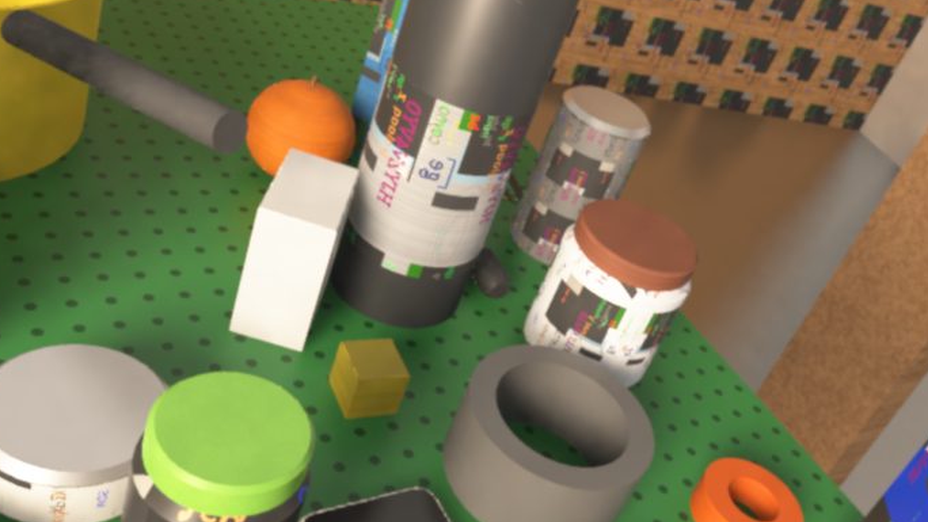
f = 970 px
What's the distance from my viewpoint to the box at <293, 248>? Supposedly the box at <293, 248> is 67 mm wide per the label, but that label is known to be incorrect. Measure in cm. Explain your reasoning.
Physical span ≈ 4.4 cm
Edge pixels: (253, 237), (333, 261)
Span in pixels = sqrt((333 - 253)^2 + (261 - 237)^2) = 84 px
Depth = focal length * physical span / span in pixels = 970 * 4.4 / 84 = 50.8 cm
